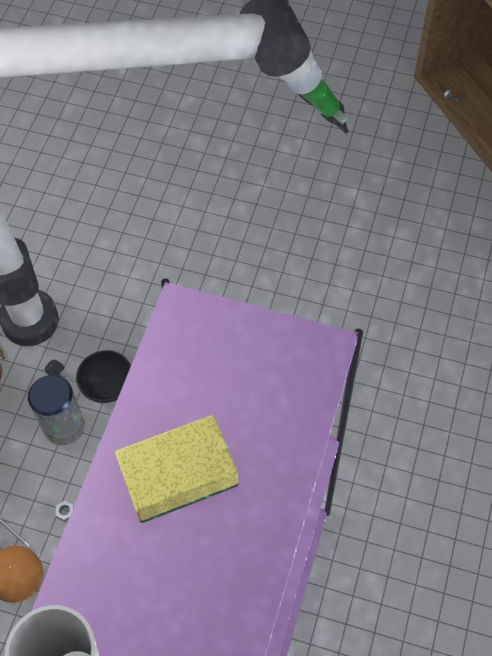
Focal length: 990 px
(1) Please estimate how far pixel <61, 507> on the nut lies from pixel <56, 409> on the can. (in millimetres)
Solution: 158 mm
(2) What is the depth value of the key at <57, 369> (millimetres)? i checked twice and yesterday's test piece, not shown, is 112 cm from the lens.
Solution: 1600 mm
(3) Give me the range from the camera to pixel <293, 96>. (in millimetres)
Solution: 1871 mm
